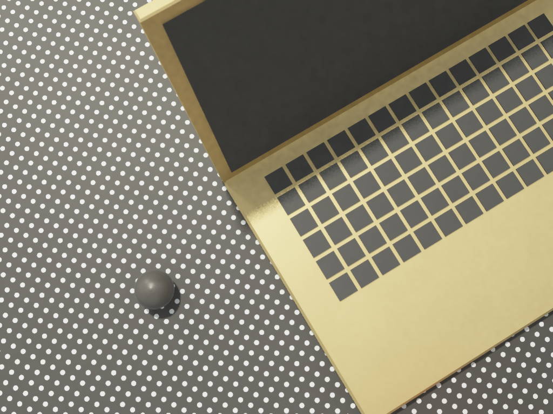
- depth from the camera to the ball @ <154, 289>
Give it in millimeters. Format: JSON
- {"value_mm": 428}
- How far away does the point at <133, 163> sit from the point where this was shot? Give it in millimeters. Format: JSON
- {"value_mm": 471}
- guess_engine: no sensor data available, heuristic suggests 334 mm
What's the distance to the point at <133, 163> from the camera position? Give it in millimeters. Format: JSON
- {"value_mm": 471}
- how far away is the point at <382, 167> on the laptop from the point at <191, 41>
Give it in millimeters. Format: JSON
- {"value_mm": 207}
